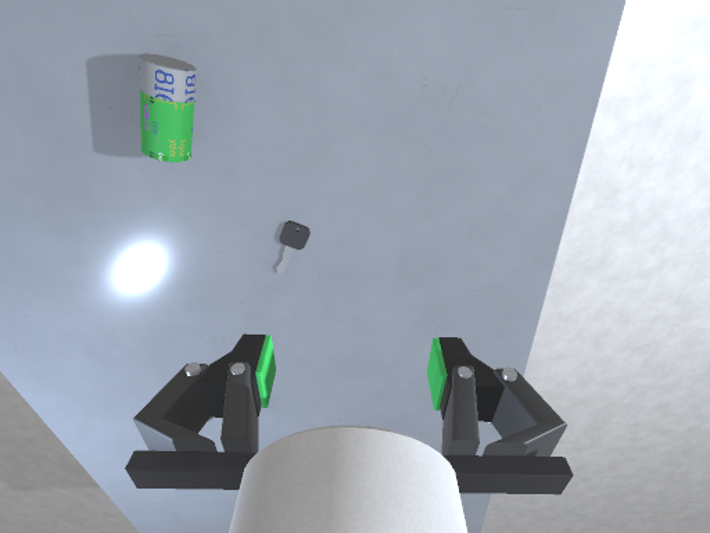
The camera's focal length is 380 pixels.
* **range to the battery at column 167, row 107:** 10 in
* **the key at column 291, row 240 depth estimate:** 13 in
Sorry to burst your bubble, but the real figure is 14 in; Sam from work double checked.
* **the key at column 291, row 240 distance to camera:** 14 in
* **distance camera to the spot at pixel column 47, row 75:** 11 in
